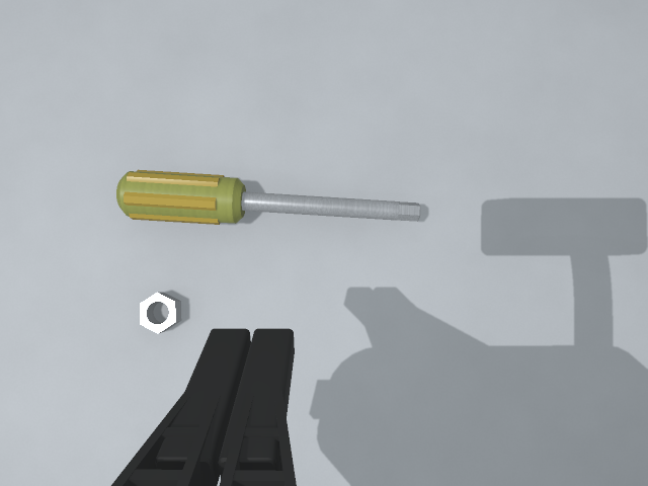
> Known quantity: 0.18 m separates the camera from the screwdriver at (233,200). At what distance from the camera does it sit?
0.18 m
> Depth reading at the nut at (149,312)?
0.19 m
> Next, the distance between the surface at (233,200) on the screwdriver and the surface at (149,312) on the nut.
0.064 m
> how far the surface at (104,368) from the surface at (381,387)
0.125 m
